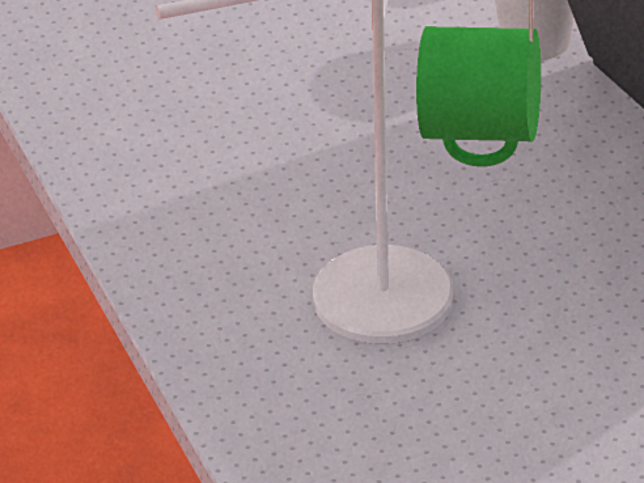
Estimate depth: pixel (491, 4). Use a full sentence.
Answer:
Measured from the camera, pixel (491, 4) is 11.4 feet away.
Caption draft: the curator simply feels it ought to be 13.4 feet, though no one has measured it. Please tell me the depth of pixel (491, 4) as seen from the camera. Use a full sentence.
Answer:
The distance between the lens and pixel (491, 4) is 11.4 feet.
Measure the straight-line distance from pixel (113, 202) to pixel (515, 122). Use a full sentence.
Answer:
The direct distance between pixel (113, 202) and pixel (515, 122) works out to 1.7 feet.
